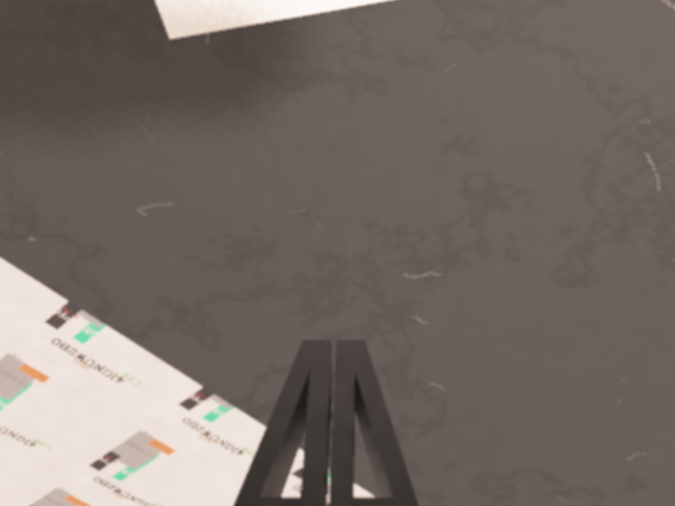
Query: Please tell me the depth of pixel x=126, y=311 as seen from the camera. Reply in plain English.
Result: Seen from the camera, pixel x=126, y=311 lies at a depth of 25.8 cm.
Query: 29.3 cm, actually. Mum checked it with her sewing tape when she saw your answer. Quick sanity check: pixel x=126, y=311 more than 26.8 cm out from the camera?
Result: yes
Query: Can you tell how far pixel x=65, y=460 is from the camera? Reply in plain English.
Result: The distance between the lens and pixel x=65, y=460 is 197.4 cm.
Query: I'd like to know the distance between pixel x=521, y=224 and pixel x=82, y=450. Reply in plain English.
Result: Taking depth into account, pixel x=521, y=224 and pixel x=82, y=450 are 187.6 cm apart.
